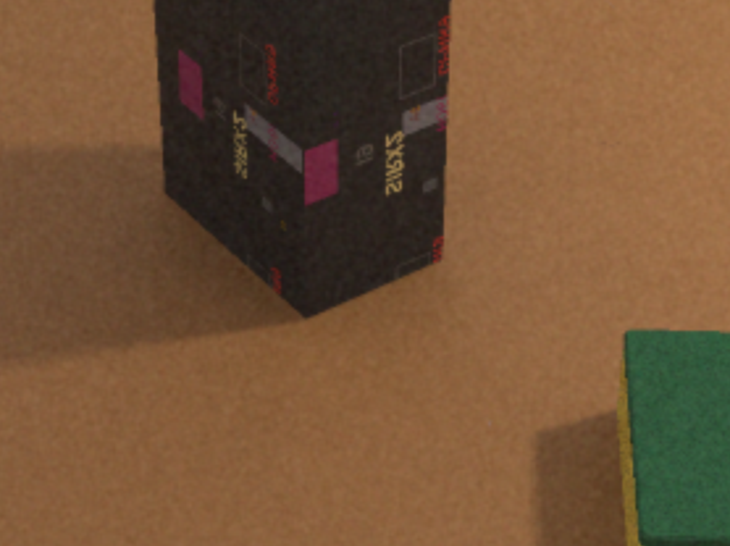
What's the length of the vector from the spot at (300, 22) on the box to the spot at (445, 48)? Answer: 6.7 cm.
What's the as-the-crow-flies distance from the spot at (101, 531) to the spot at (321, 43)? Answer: 17.5 cm.
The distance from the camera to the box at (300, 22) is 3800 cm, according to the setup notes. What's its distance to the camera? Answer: About 77.9 cm, going by the photo. Is 3800 cm a typo?
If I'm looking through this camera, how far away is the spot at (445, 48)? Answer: 82.5 cm.
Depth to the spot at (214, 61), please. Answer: 84.1 cm.
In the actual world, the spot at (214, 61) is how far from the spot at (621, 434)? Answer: 19.5 cm.
